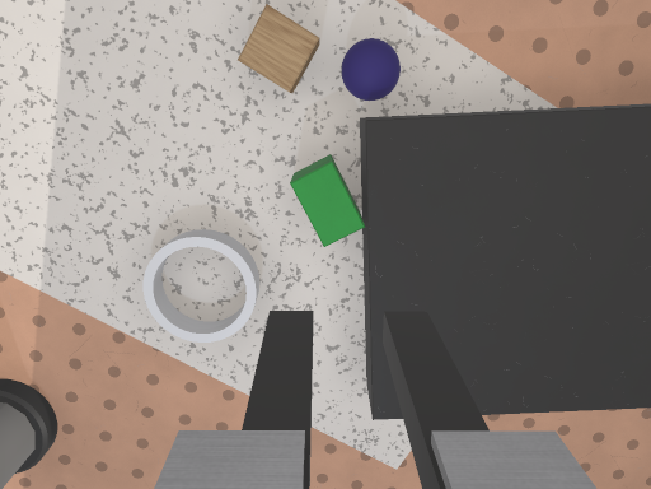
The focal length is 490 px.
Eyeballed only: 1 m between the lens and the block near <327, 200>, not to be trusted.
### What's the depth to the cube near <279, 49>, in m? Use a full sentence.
The cube near <279, 49> has a depth from the camera of 0.337 m.

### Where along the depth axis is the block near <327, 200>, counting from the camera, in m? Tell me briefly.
The camera depth at the block near <327, 200> is 0.353 m.

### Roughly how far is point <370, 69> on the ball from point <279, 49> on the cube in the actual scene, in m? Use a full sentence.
Measured in 3D, the distance from point <370, 69> on the ball to point <279, 49> on the cube is 0.064 m.

